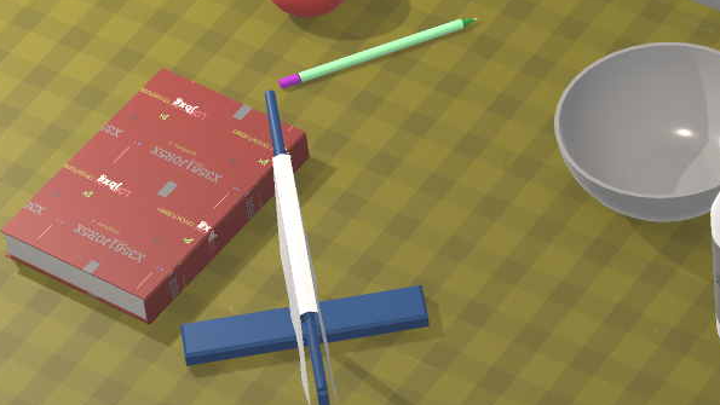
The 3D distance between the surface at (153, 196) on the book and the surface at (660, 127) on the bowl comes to 34 cm.
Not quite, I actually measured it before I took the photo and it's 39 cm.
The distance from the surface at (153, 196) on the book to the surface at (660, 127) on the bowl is 39 cm.
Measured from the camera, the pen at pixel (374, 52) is 359 cm away.
